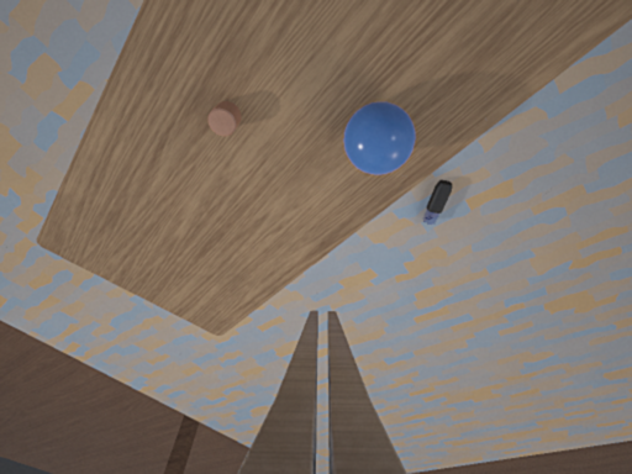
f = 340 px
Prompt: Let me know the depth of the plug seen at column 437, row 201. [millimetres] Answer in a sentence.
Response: Relative to the camera, the plug seen at column 437, row 201 sits at a depth of 328 millimeters.

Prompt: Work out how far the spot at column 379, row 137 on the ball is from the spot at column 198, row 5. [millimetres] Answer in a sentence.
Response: A straight line from the spot at column 379, row 137 on the ball to the spot at column 198, row 5 would be 166 millimeters long.

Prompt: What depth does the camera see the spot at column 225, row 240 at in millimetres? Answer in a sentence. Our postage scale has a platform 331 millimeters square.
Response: The spot at column 225, row 240 is at a depth of 392 millimeters.

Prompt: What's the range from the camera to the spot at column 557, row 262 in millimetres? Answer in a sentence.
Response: Seen from the camera, the spot at column 557, row 262 lies at a depth of 381 millimeters.

